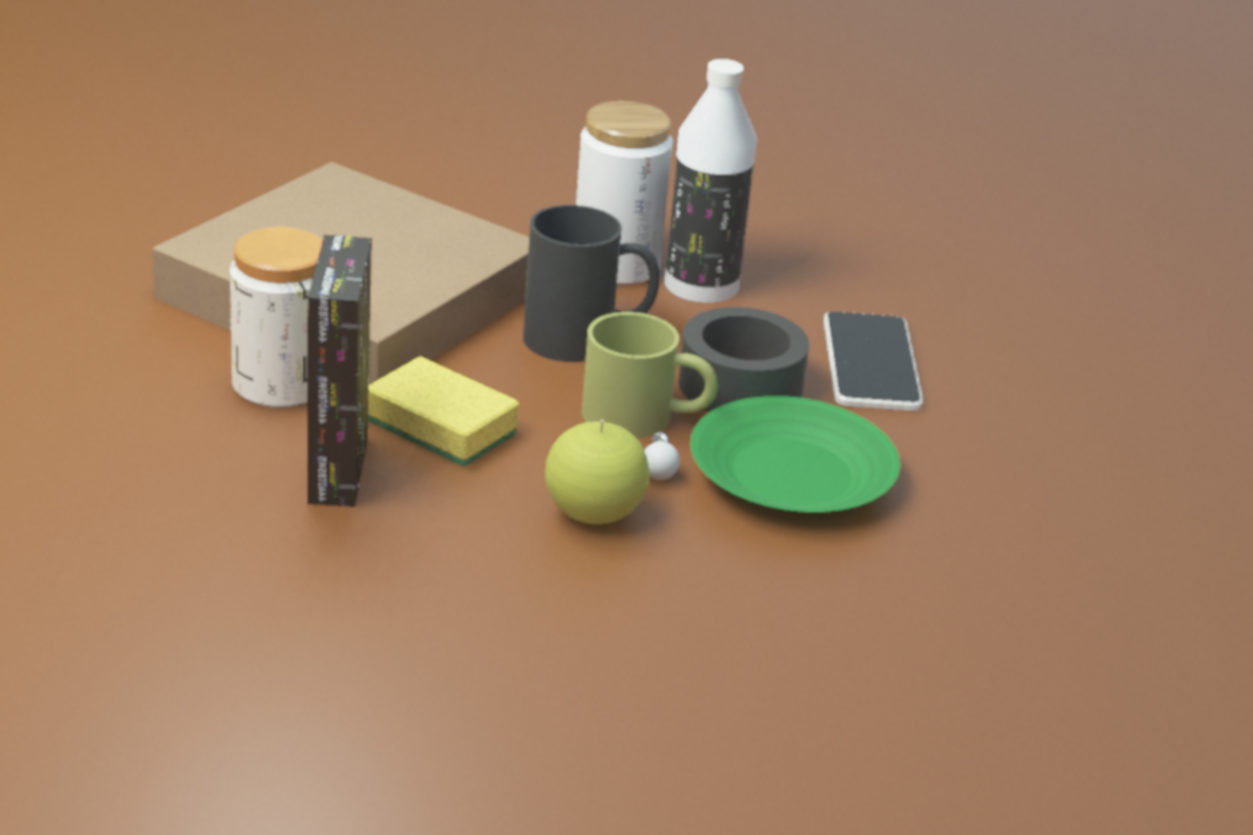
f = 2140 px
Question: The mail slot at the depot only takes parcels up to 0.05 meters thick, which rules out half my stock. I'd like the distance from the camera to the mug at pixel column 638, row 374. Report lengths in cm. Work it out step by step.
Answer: Real size ≈ 10.5 cm
Opposite edges: (586, 371), (716, 381)
Apparent size = sqrt((716 - 586)^2 + (381 - 371)^2) = 130 px
Depth = focal length * real size / apparent size = 2140 * 10.5 / 130 = 172.8 cm
